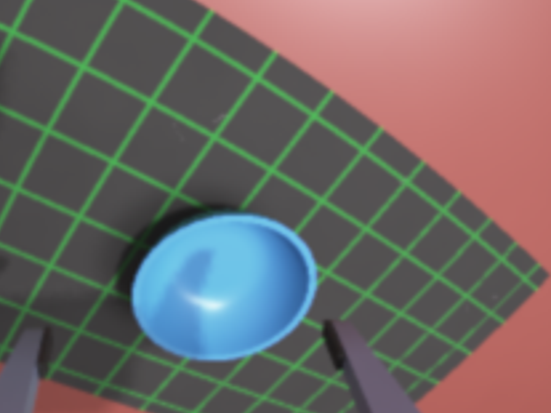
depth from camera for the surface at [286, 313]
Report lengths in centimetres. 27.7cm.
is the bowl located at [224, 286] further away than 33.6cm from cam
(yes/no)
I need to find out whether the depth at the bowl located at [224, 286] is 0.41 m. No.
